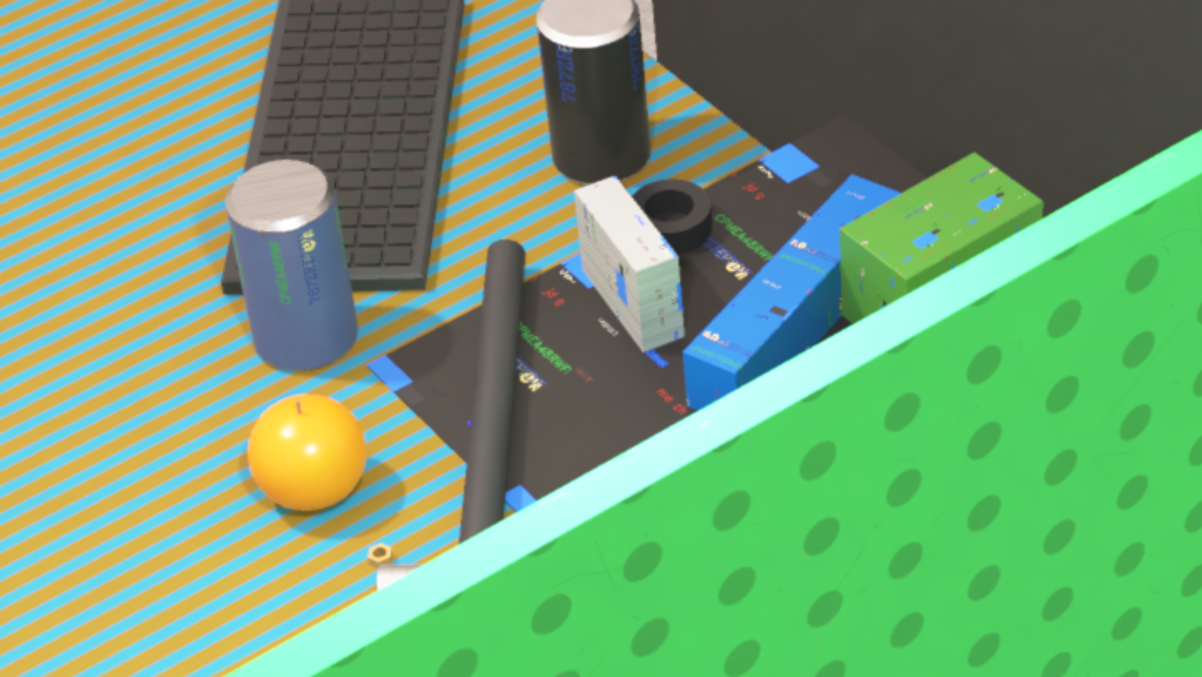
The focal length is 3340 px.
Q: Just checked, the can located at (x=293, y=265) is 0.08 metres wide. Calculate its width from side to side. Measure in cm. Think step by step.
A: Actual span = 8.0 cm, as given
No estimate is needed, so the answer is 8.0 cm.
